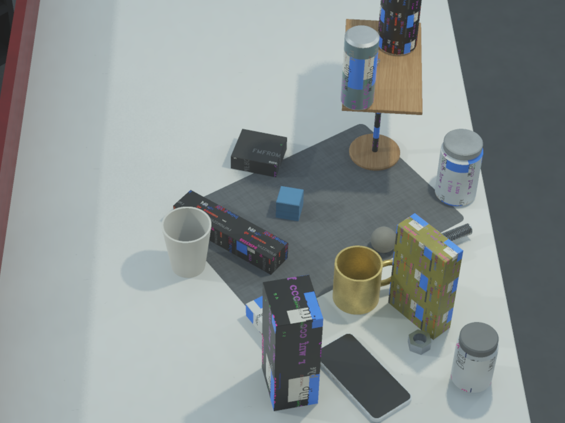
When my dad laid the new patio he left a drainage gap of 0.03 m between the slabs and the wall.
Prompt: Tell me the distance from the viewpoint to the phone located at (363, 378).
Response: approx. 2 m

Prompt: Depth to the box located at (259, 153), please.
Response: approx. 2.3 m

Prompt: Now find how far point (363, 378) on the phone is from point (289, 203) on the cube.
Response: approx. 0.35 m

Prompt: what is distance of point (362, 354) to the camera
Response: approx. 2.03 m

